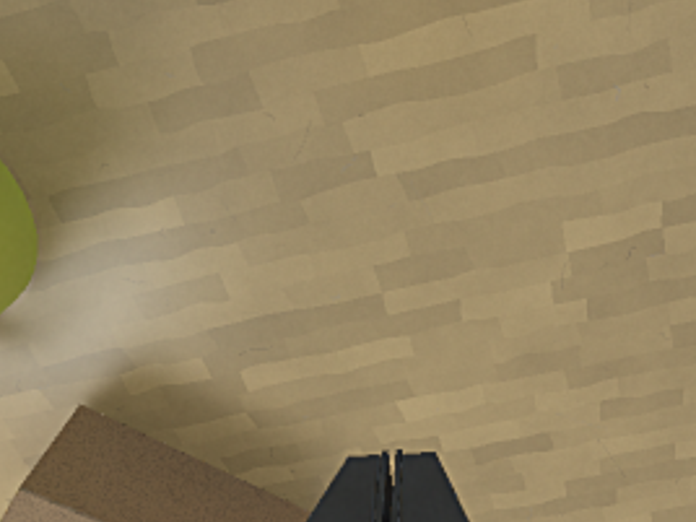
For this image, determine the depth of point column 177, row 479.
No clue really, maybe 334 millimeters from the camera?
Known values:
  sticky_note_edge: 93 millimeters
294 millimeters
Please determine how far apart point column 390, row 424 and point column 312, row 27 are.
159 millimeters
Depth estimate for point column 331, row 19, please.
216 millimeters
